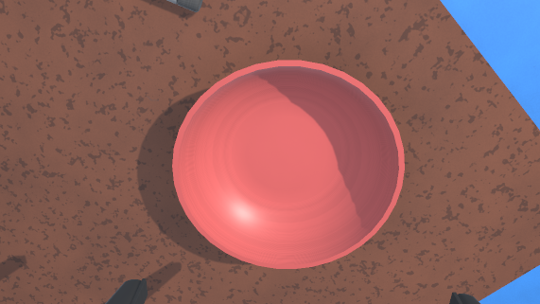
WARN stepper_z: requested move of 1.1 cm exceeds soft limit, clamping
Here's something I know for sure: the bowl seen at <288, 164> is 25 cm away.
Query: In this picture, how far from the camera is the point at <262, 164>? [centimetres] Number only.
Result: 25
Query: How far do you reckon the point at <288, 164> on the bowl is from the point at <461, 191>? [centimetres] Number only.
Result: 11.3
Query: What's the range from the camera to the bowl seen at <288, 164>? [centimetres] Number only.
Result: 25
